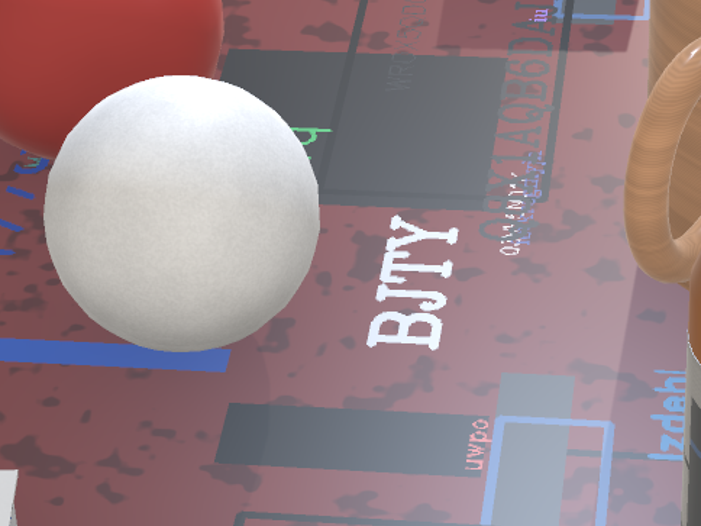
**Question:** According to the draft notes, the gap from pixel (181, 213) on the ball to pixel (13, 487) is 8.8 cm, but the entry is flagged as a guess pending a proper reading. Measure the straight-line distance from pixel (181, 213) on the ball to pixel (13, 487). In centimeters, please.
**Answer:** 7.3

